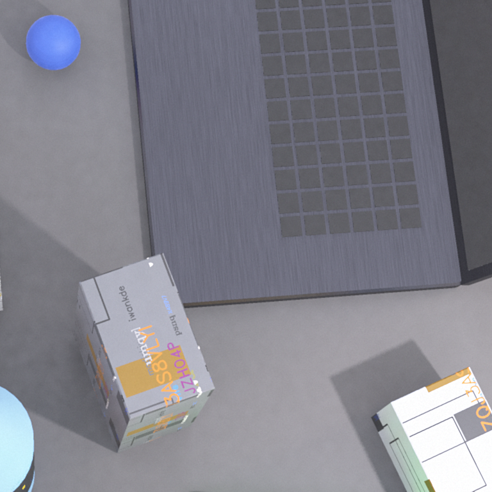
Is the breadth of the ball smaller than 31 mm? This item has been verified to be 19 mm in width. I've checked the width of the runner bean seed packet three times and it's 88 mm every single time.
Yes.
